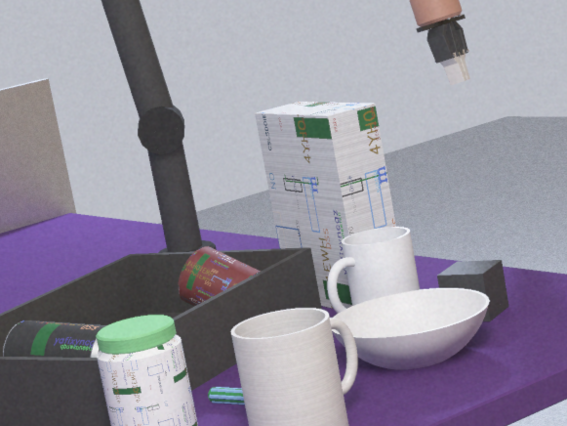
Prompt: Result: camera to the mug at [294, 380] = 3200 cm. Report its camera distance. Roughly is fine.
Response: I think there's been a mix-up: it looks like 132 cm, not 3200 cm.

